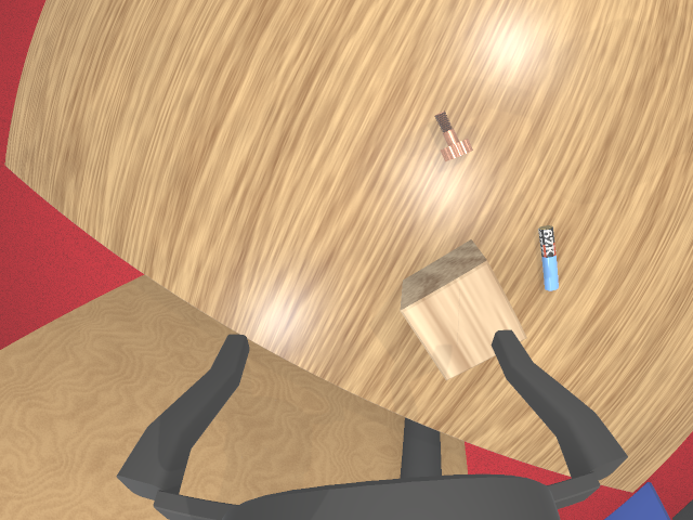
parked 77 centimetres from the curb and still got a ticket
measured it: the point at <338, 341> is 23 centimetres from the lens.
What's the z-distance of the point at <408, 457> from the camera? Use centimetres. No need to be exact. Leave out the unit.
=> 56
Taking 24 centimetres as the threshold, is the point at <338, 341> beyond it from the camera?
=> nope
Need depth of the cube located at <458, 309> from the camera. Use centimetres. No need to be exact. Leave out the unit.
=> 16
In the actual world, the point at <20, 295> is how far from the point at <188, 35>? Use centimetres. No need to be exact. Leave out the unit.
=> 195
